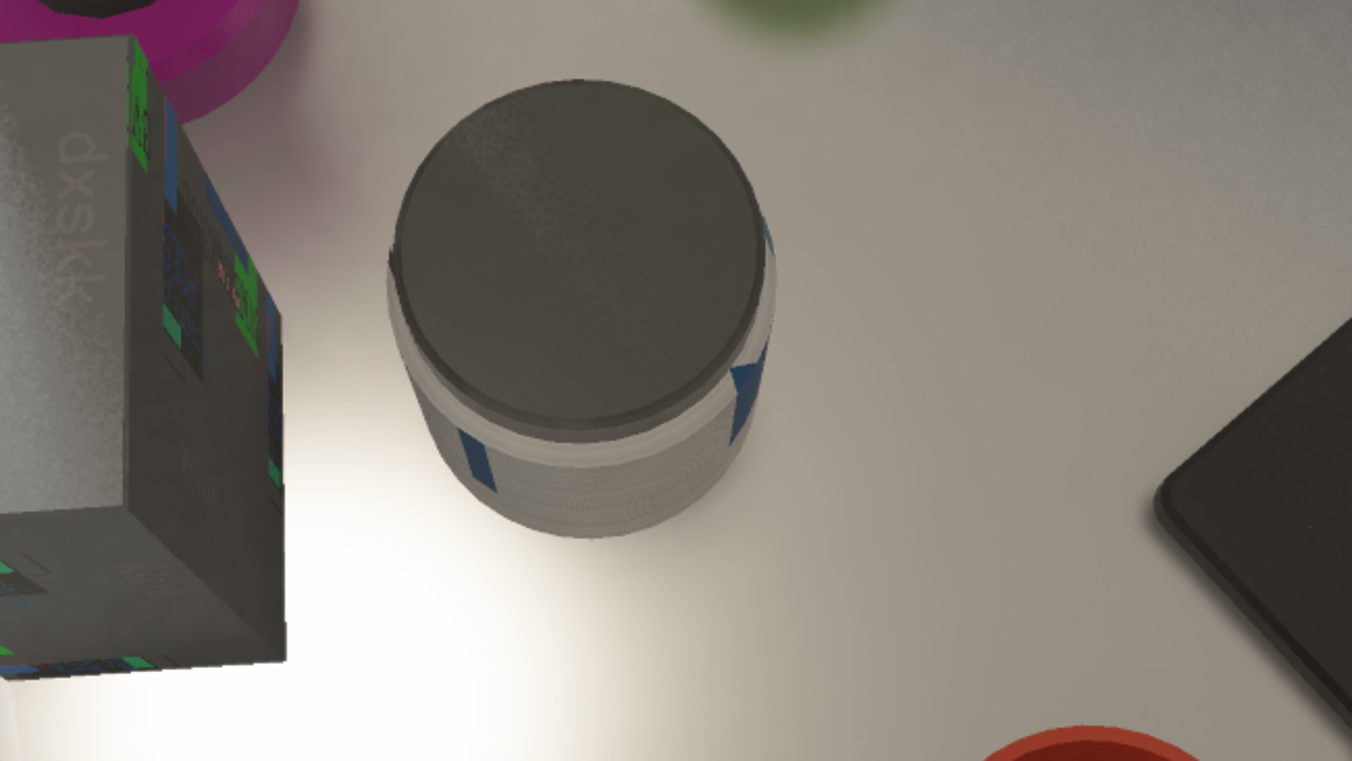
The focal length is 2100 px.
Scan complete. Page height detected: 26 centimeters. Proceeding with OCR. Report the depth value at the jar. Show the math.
Real span ≈ 8.3 cm
Edges: (387, 271), (765, 343)
Span in the image = √((765 − 387)² + (343 − 271)²) = 385 px
Distance from the camera = focal length × real span ÷ span in the image = 2100 × 8.3 ÷ 385 = 45.3 cm
